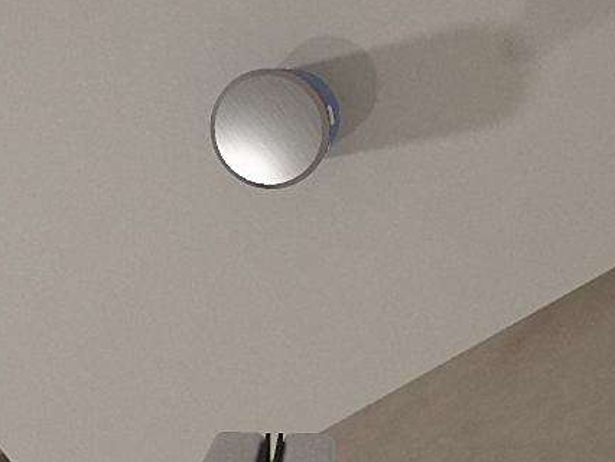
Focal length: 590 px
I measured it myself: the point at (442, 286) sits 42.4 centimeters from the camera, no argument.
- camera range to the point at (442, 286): 42.4 centimeters
